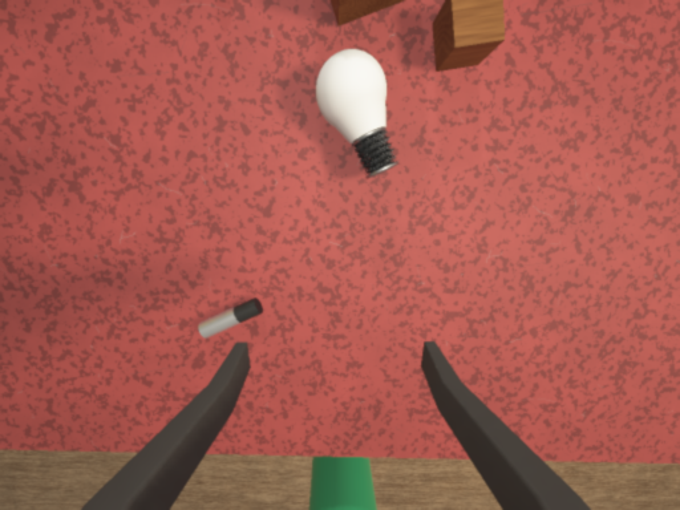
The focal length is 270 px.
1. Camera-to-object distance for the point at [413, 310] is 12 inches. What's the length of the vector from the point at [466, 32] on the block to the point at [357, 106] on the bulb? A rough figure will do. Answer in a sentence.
As the crow flies, the point at [466, 32] on the block to the point at [357, 106] on the bulb is 4 inches.
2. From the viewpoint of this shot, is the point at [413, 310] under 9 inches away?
no
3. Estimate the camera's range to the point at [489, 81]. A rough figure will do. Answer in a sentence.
Seen from the camera, the point at [489, 81] lies at a depth of 10 inches.
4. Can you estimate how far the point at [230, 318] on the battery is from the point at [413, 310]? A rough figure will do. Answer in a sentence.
As the crow flies, the point at [230, 318] on the battery to the point at [413, 310] is 8 inches.
